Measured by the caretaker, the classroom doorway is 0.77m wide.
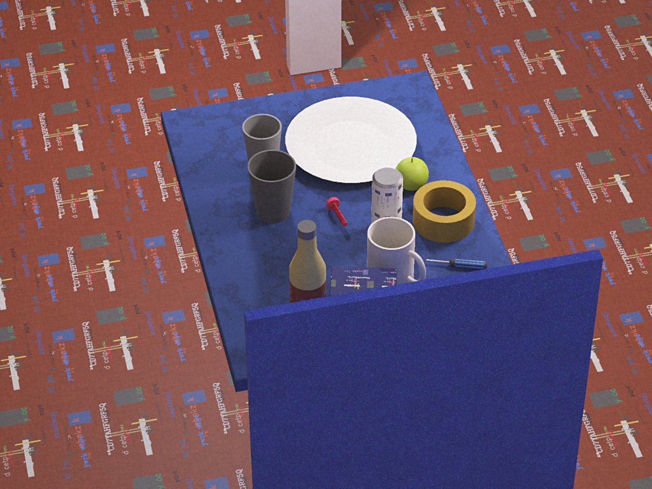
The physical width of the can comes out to 0.05m.
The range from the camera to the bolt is 3.49m.
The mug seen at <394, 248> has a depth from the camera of 3.28m.
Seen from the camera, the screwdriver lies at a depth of 3.39m.
